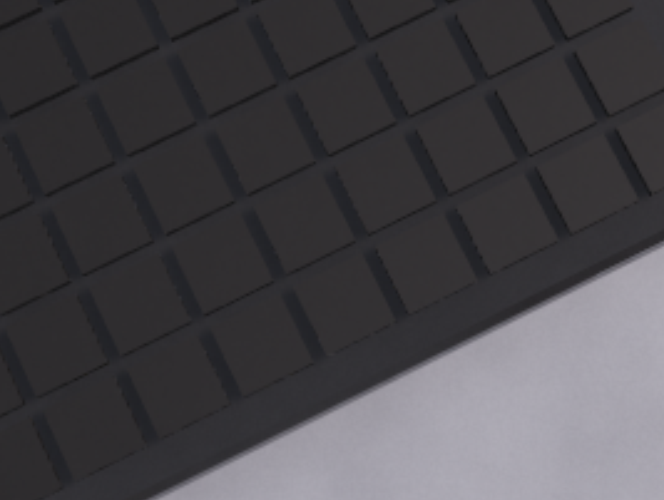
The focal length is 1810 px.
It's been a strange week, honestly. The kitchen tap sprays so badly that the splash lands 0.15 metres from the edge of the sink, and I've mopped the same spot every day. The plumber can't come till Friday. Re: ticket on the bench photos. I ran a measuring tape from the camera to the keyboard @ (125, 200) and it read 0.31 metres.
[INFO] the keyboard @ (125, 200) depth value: 0.31 metres.
